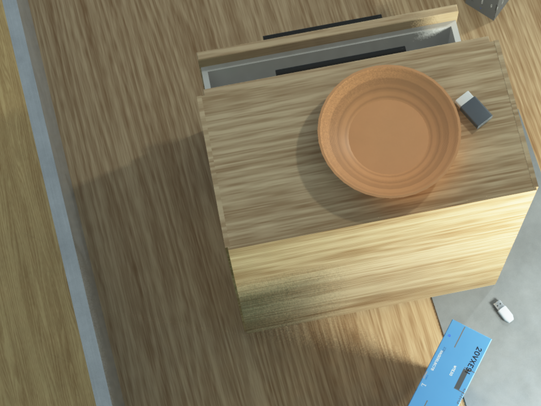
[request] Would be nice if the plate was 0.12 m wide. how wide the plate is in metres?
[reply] 0.17 m.
